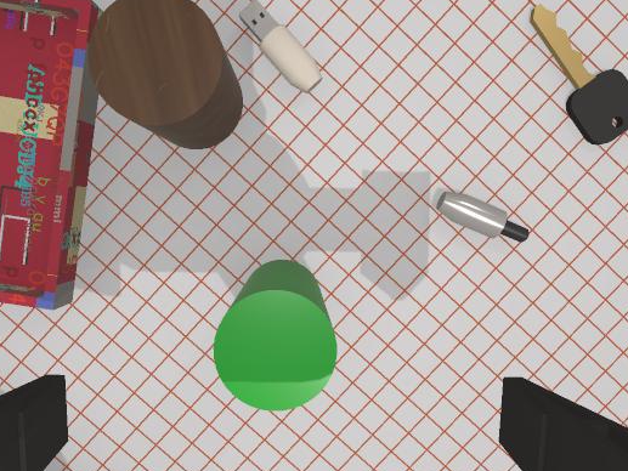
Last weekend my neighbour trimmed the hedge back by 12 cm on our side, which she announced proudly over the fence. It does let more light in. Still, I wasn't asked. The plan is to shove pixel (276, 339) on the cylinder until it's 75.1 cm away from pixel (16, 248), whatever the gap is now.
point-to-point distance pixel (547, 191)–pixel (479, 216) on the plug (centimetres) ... 3.3
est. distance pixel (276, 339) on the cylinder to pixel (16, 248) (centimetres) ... 11.8
